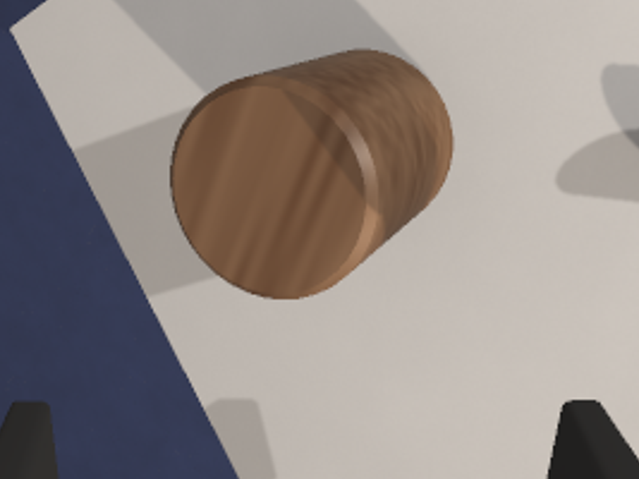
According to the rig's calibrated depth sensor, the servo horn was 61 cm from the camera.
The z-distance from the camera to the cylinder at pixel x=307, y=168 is 14 cm.
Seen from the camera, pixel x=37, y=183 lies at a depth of 136.4 cm.
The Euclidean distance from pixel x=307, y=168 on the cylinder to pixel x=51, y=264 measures 132.3 cm.
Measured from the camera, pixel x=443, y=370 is 19.4 cm away.
